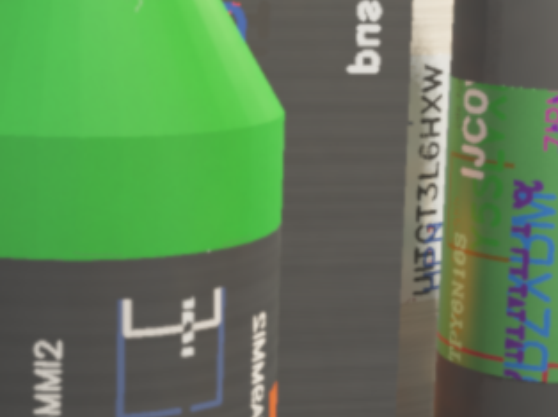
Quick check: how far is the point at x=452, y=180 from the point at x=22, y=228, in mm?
225
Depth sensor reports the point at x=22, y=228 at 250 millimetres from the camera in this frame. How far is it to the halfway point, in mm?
125
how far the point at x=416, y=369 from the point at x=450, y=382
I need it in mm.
68
